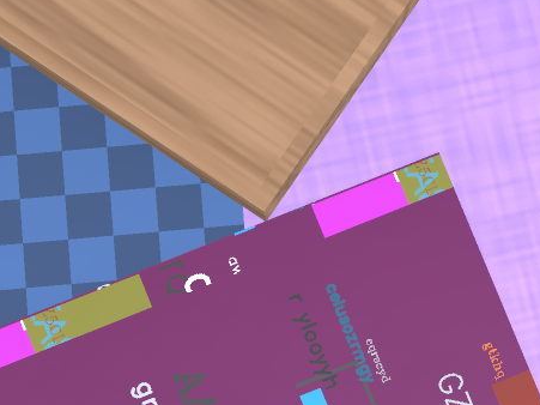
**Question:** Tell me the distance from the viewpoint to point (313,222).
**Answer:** 4.6 feet

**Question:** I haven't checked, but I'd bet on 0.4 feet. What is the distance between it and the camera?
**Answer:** 4.6 feet

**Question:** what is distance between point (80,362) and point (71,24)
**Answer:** 0.4 feet

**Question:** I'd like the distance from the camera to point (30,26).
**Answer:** 4.7 feet

